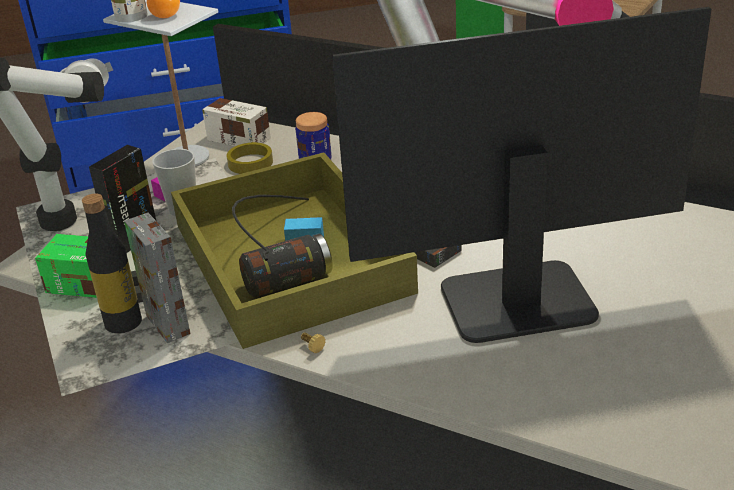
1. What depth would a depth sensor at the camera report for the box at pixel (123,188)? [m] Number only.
1.67
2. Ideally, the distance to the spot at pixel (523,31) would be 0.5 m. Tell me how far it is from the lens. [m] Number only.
1.28
